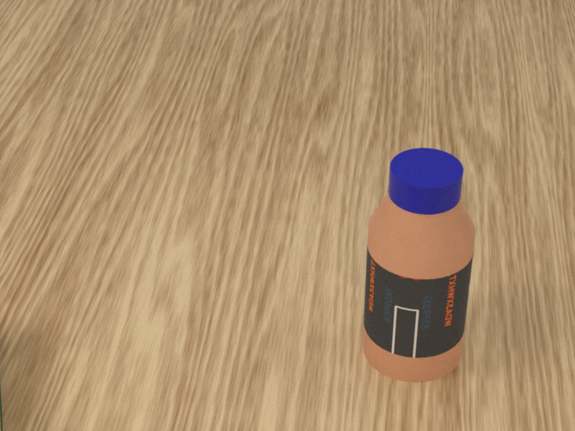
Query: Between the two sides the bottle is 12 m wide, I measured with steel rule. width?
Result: It looks closer to 0.044 m, so I'd double-check that 12 m.
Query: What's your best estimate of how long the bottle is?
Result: 0.106 m
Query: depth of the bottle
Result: 0.464 m
